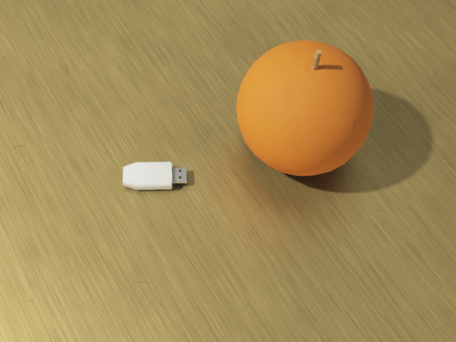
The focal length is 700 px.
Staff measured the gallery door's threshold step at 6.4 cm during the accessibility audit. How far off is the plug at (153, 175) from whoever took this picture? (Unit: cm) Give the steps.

True size ≈ 2.9 cm
Edge pixels: (123, 175), (186, 175)
Size in the image = 186 − 123 = 63 px
Distance = focal length × true size / size in the image = 700 × 2.9 / 63 = 32.2 cm
